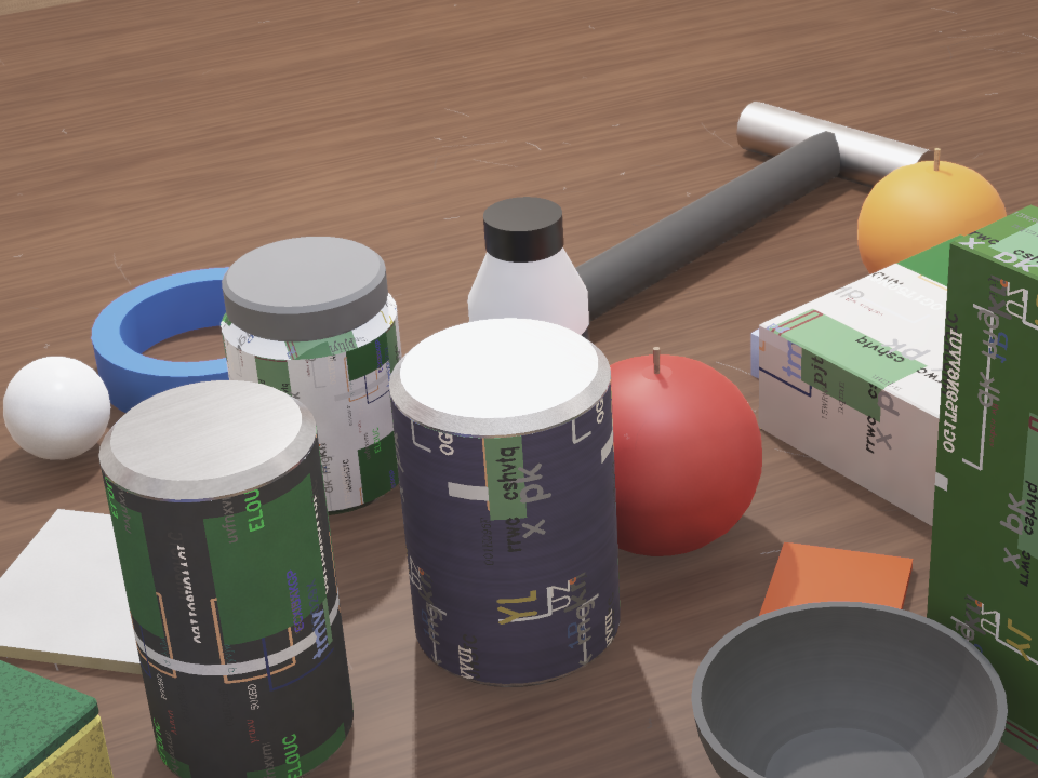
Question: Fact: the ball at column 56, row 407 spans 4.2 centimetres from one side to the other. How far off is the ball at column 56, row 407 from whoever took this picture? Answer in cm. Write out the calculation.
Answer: Physical span ≈ 4.2 cm (from the question)
Opposite edges: (3, 408), (109, 408)
Span in pixels = 109 - 3 = 106 px
Focal length ≈ 1950 px
Depth = focal length * physical span / span in pixels = 1950 * 4.2 / 106 = 77.3 cm
